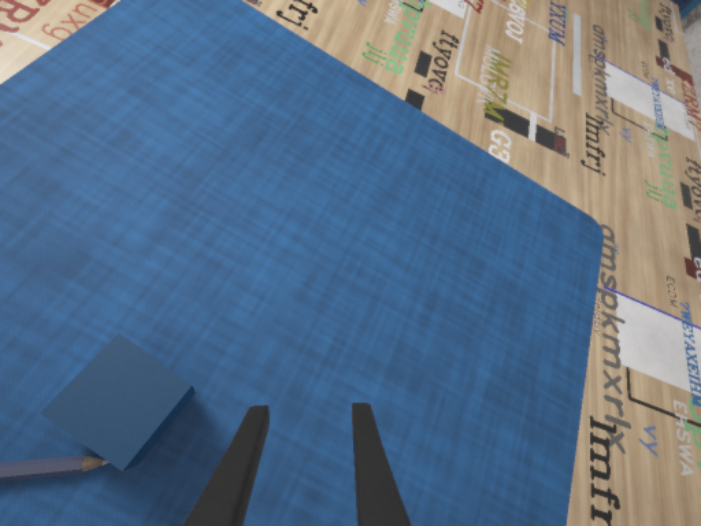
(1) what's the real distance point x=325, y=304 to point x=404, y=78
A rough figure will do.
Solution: ~0.23 metres
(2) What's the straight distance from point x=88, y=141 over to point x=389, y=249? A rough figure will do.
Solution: ~0.2 metres
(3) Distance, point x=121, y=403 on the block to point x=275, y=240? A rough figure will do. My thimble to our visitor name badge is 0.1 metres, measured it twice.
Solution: ~0.13 metres
